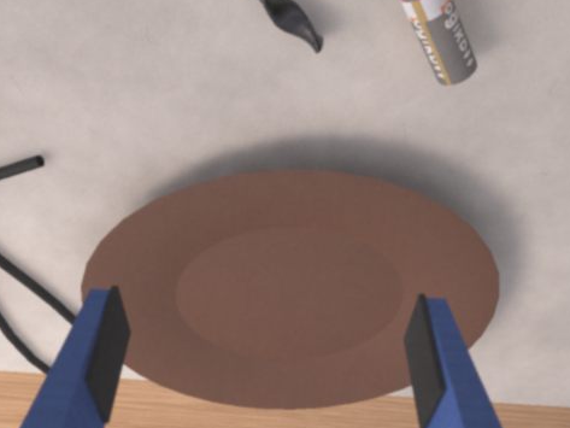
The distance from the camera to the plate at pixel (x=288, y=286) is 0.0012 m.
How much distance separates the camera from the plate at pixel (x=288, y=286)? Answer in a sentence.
It looks closer to 0.287 m, so I'd double-check that 0.0012 m.
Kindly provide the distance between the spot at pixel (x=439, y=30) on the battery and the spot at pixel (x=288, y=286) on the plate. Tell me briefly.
~0.157 m
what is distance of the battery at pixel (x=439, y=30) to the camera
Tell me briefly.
Estimated at 0.173 m.
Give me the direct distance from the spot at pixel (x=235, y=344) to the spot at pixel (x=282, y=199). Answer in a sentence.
The distance is about 0.134 m.
